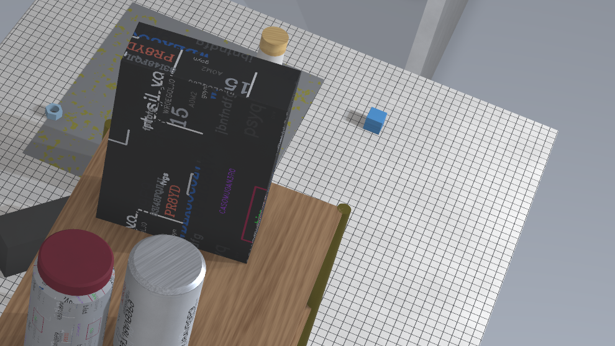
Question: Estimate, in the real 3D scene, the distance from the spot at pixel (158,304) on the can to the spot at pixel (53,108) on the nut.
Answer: 75 centimetres

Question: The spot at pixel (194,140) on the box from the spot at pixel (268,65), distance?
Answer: 9 centimetres

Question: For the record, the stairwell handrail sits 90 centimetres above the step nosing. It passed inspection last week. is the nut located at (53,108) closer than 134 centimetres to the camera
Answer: nope

